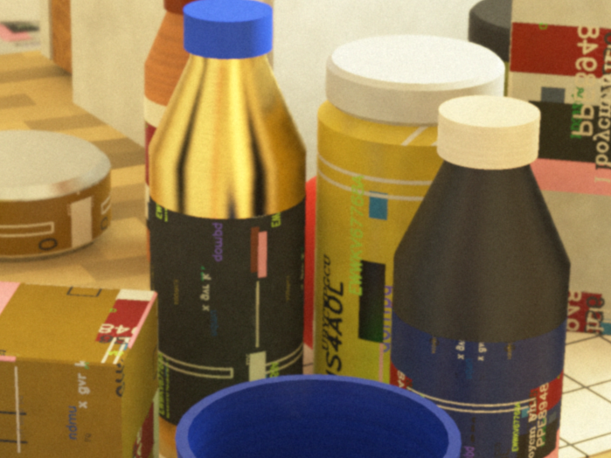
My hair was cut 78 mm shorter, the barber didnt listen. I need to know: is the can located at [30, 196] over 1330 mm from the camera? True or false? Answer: false
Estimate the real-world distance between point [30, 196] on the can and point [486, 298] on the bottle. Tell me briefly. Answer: Roughly 339 mm in a straight line.
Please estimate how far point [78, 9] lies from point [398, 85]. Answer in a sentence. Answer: The distance is about 449 mm.
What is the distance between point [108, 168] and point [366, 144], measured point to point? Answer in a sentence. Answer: It's about 271 mm.
